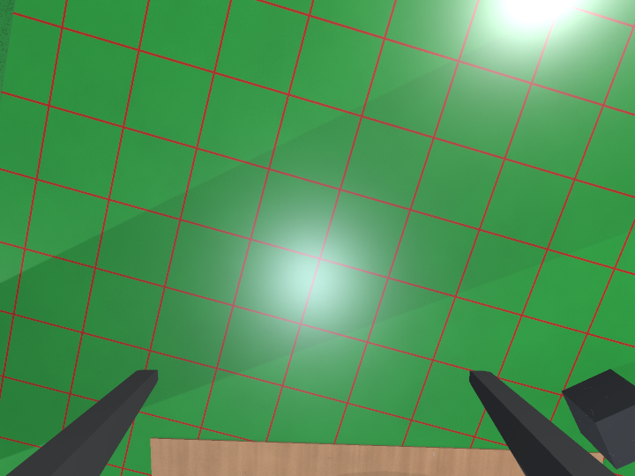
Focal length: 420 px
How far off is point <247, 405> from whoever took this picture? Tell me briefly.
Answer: Approximately 22.6 cm.
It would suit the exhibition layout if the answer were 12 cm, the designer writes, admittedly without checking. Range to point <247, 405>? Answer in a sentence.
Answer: Point <247, 405> sits about 22.6 cm away.
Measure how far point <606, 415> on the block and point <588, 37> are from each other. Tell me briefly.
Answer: Just about 17.8 cm.
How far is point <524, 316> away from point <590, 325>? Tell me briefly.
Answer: Somewhere around 3.5 cm.
